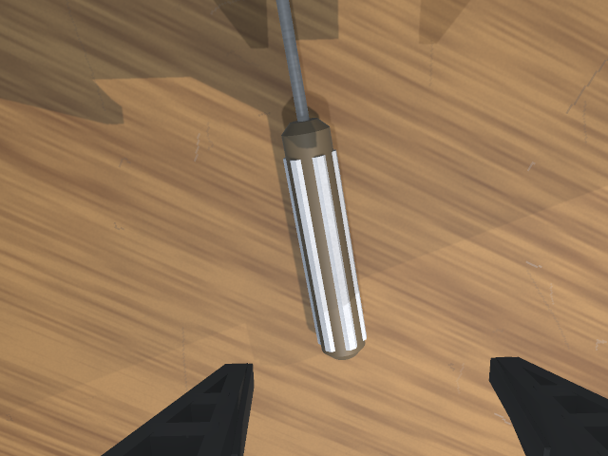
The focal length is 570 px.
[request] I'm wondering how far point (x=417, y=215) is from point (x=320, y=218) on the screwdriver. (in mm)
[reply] 35 mm
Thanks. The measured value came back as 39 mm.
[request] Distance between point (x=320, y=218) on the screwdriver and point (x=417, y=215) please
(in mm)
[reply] 39 mm
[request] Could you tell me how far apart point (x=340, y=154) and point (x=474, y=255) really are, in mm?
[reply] 62 mm
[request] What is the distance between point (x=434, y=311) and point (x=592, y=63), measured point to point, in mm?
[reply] 101 mm
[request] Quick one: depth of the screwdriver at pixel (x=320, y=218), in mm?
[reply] 187 mm
